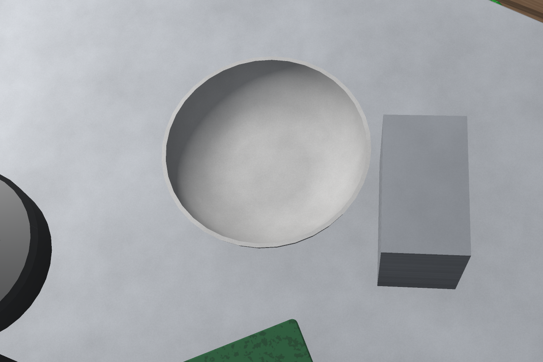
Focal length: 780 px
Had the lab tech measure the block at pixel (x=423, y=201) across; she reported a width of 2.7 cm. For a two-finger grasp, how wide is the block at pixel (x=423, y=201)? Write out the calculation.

Real span = 2.7 cm (as stated)
There's nothing to calculate: the width is 2.7 cm.
